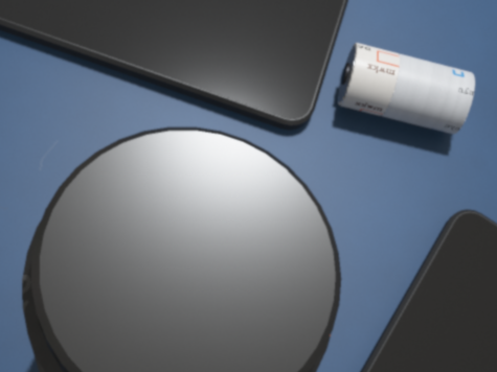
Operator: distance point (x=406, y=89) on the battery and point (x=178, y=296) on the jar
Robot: The direct distance between point (x=406, y=89) on the battery and point (x=178, y=296) on the jar works out to 18.8 cm.
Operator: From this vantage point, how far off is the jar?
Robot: The distance between the lens and the jar is 22.1 cm.
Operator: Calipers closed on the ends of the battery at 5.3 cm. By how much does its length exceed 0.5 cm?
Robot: That would be 4.8 cm.
